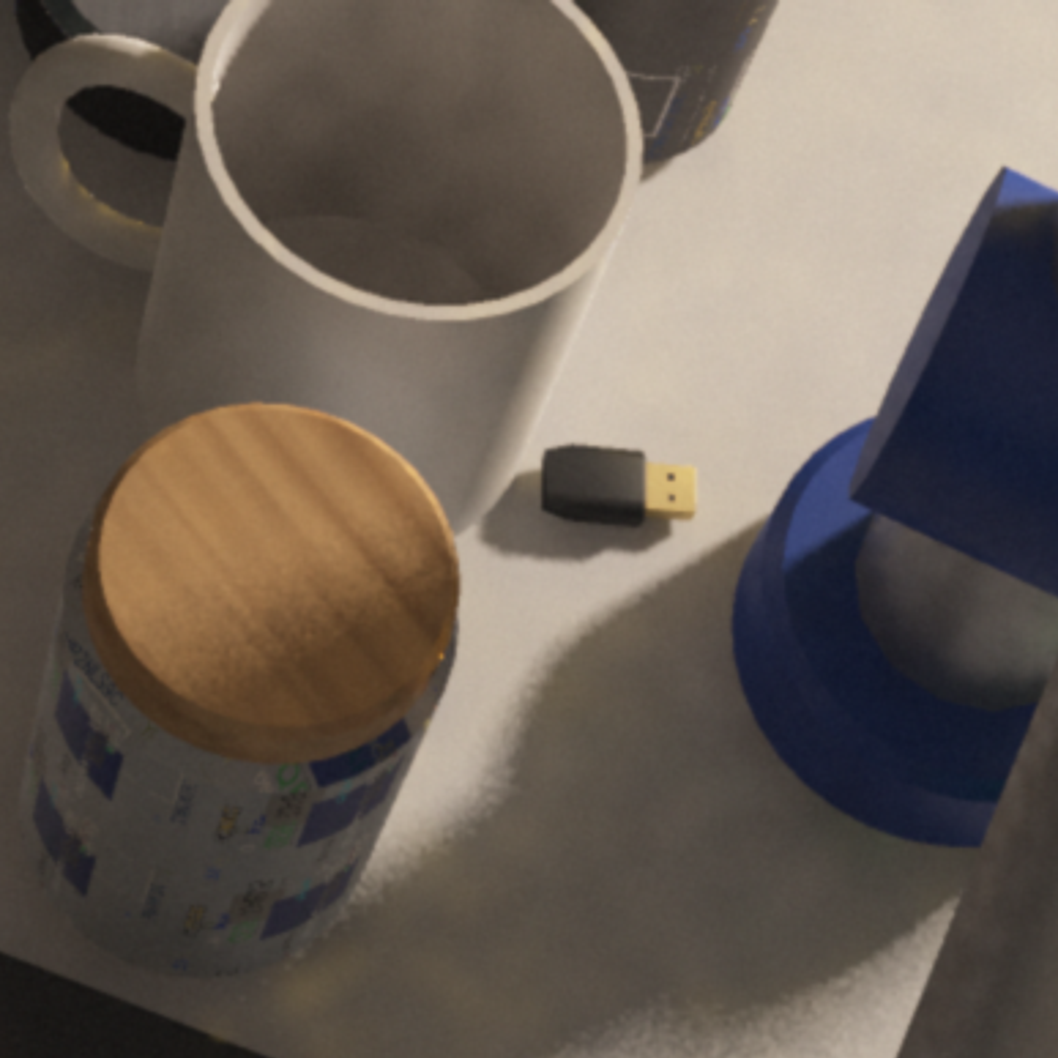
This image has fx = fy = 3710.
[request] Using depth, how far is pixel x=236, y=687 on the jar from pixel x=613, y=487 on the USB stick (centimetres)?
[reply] about 18.9 centimetres
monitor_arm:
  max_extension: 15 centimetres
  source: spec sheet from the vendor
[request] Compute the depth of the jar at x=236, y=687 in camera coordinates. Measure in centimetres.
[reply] about 66.3 centimetres
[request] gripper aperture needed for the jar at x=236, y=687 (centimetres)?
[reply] about 7.1 centimetres
